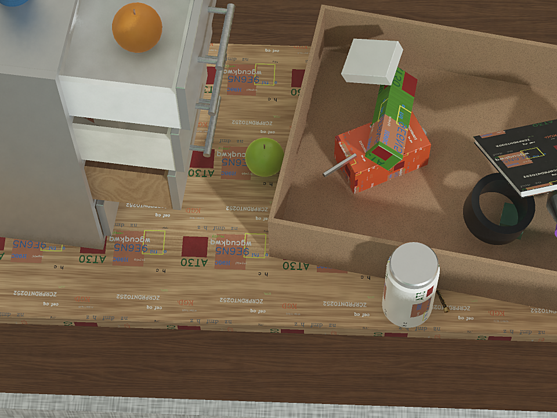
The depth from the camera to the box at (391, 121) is 2.2m.
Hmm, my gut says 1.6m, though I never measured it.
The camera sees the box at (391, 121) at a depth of 2.2m.
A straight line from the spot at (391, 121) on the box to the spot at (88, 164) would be 0.5m long.
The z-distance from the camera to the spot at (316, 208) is 2.2m.
